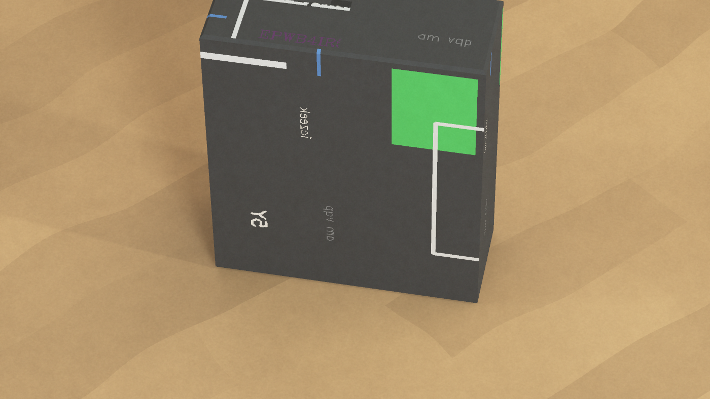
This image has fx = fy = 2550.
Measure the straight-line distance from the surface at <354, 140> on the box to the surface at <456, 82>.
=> Approximately 0.033 meters
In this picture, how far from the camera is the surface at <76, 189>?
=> Approximately 0.674 meters
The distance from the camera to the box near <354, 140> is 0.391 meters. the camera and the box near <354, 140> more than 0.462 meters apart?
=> Nope
